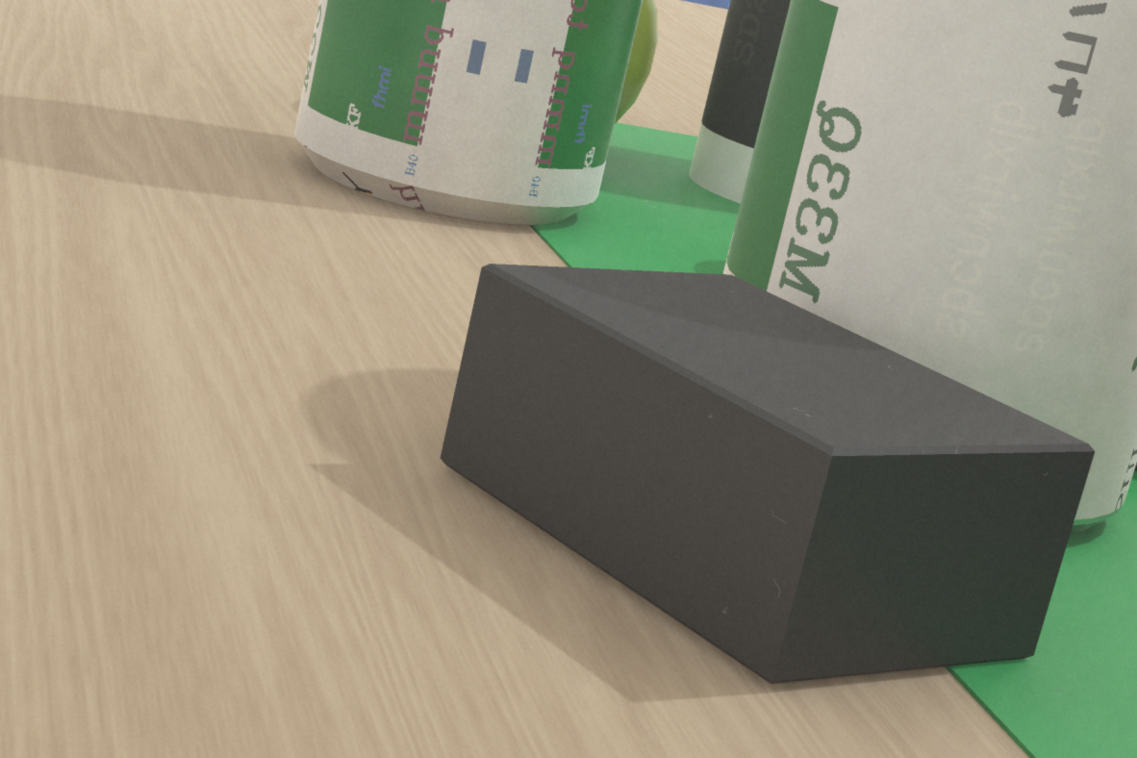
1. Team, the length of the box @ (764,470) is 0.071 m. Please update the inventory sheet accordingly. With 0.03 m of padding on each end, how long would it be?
That comes to 0.131 m.
